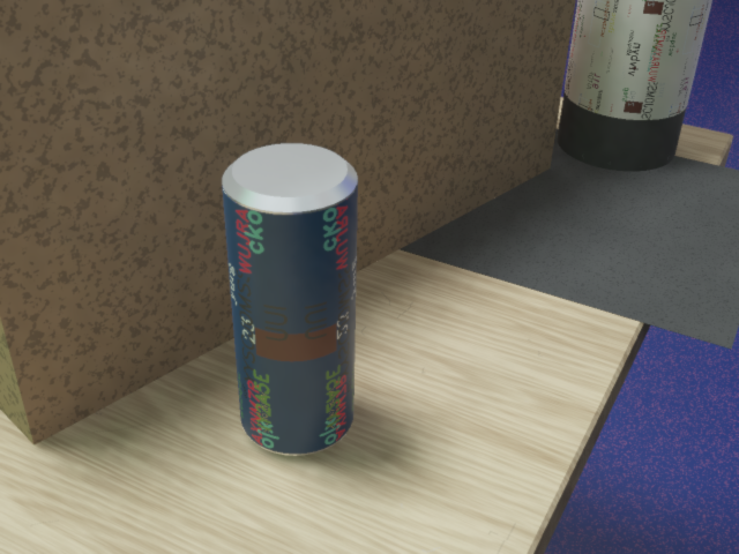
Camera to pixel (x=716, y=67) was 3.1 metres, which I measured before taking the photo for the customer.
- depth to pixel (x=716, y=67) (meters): 3.1
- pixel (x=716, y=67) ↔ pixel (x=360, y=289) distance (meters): 2.837
